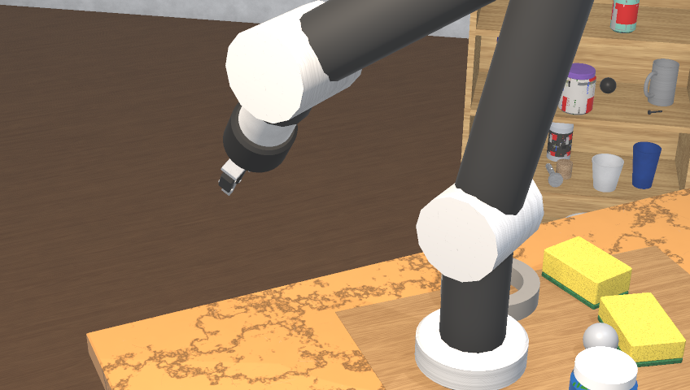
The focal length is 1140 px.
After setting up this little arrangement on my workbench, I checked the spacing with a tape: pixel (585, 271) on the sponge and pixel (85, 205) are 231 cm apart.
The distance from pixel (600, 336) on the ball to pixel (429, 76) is 312 cm.
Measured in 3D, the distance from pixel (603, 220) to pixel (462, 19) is 320 cm.
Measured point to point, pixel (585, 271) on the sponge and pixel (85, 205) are 231 cm apart.
